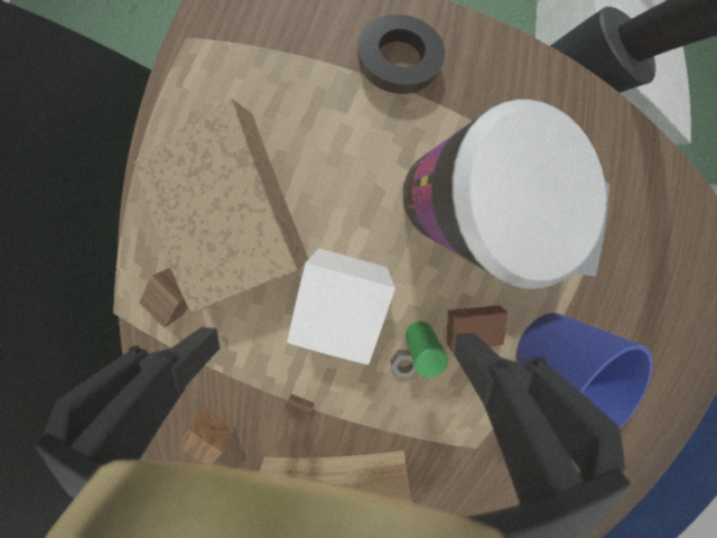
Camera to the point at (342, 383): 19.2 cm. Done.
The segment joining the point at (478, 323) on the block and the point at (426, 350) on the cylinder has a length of 4.5 cm.
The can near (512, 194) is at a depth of 6.6 cm.
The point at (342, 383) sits 19.2 cm from the camera.
